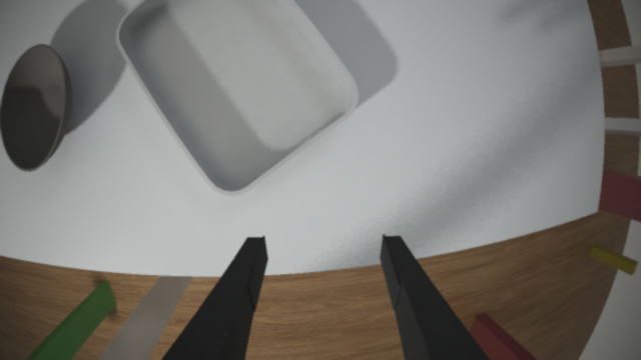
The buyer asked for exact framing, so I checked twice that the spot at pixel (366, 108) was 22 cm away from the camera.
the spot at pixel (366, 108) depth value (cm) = 22
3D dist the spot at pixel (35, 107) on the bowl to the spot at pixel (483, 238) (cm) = 50.9
